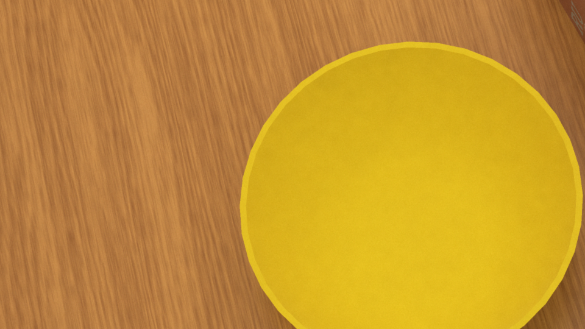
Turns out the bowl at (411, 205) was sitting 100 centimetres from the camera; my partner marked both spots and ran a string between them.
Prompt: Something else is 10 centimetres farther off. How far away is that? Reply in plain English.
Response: That would be 110 centimetres.

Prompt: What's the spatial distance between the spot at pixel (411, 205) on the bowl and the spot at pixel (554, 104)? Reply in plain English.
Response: 9 centimetres

